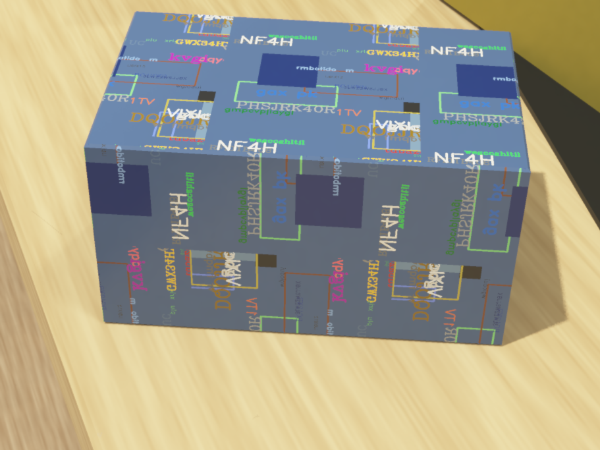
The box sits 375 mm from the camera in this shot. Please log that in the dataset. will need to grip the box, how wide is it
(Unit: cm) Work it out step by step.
Depth ≈ 37.5 cm, as given
Edges: (86, 164), (528, 189)
Apparent span = √((528 - 86)² + (189 - 164)²) = 443 px
Focal length ≈ 1190 px
Real span = depth × apparent span / focal length = 37.5 × 443 / 1190 = 14.0 cm
